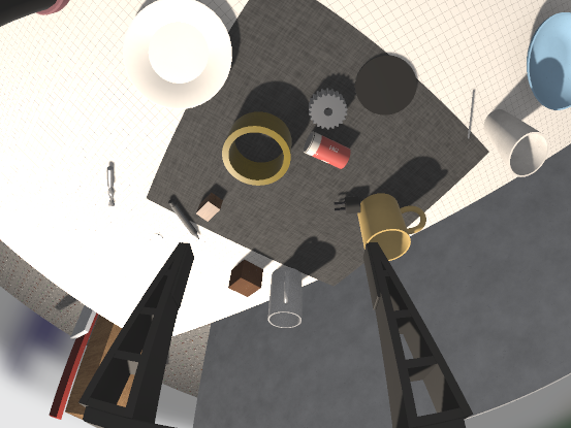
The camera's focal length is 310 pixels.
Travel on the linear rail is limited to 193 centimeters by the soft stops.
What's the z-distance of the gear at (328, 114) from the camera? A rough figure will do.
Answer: around 40 centimeters
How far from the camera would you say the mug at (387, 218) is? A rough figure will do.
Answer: around 46 centimeters
